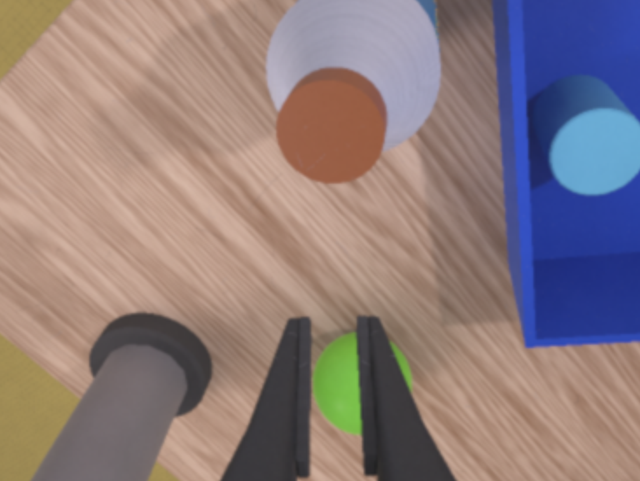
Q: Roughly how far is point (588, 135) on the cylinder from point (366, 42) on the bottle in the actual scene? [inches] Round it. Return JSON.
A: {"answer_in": 6}
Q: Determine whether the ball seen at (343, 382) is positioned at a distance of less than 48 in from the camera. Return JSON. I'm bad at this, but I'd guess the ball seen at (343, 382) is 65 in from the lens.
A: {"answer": true}
